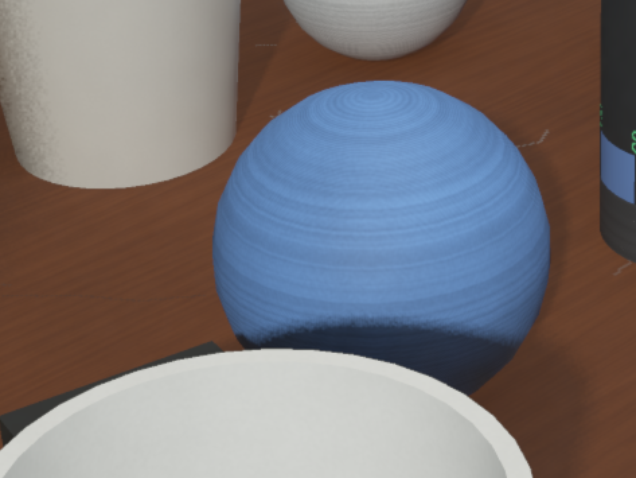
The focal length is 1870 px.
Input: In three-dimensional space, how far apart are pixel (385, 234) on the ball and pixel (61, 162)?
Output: Around 16 cm.
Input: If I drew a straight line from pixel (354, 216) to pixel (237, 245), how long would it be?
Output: Around 2.6 cm.
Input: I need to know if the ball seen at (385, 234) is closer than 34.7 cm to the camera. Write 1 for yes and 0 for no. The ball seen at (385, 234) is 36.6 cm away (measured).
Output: 0
